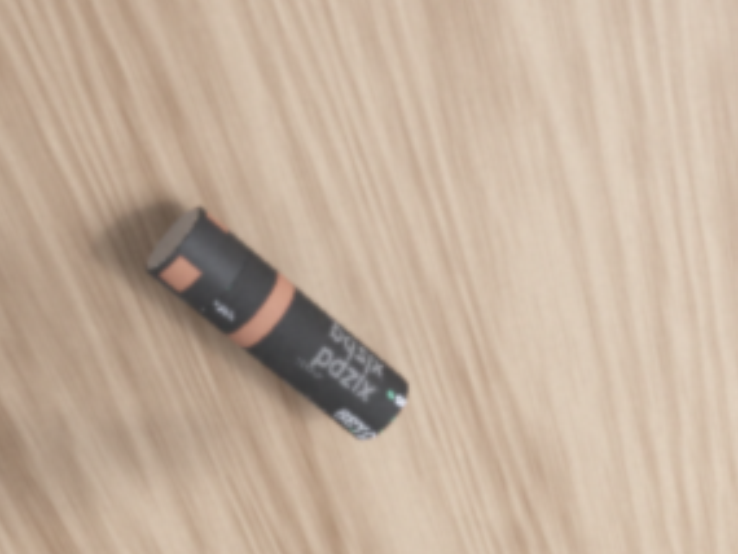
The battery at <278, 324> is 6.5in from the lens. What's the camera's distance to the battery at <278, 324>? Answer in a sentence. Relative to the camera, the battery at <278, 324> sits at a depth of 6.5in.
